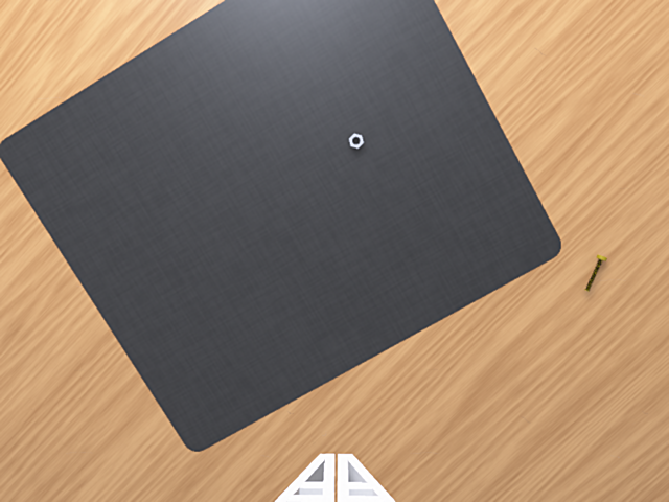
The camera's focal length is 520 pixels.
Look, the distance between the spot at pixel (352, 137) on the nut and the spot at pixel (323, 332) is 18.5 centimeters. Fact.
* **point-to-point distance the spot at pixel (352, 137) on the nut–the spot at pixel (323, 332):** 18.5 centimeters
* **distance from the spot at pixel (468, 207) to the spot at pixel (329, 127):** 14.8 centimeters
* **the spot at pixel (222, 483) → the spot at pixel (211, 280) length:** 20.7 centimeters
